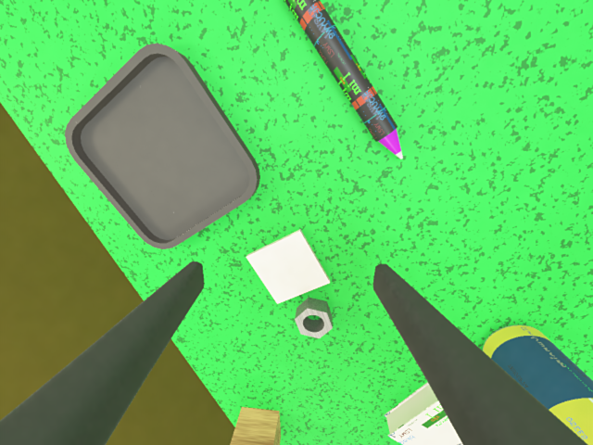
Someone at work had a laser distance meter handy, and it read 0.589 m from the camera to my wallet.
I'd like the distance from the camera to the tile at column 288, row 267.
0.232 m.
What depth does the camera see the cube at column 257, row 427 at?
0.291 m.
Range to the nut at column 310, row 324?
0.249 m.
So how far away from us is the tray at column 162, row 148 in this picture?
0.208 m.
